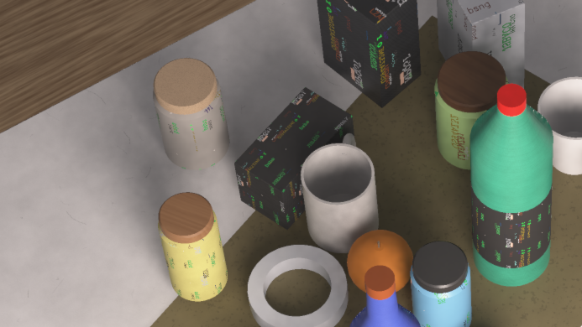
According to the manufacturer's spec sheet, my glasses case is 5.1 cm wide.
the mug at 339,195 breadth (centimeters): 8
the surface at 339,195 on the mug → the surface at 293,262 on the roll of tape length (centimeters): 11
